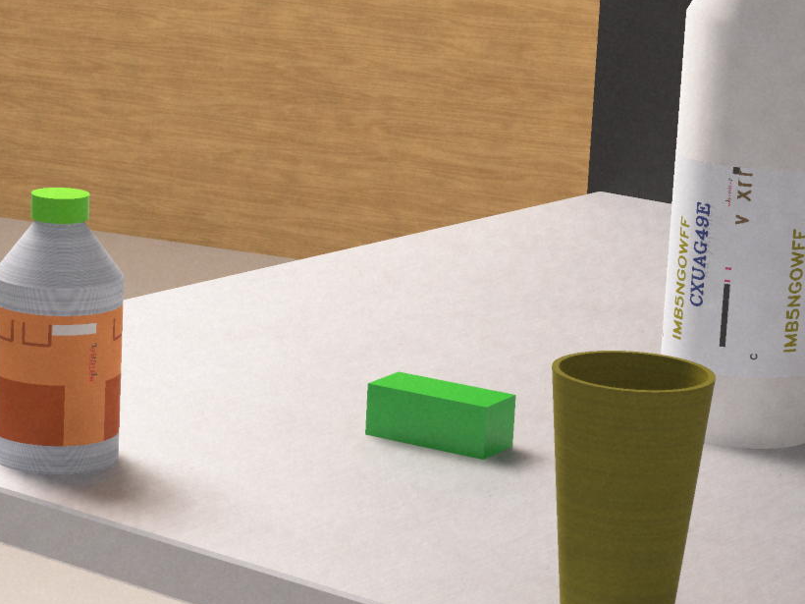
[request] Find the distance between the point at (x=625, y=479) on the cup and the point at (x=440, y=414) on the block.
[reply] It's about 29 centimeters.
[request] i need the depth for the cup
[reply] Close to 122 centimeters.
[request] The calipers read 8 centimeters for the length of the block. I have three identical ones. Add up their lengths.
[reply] It works out to 24 centimeters.
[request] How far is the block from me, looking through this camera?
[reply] 150 centimeters from the camera.
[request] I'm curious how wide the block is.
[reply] 4 centimeters
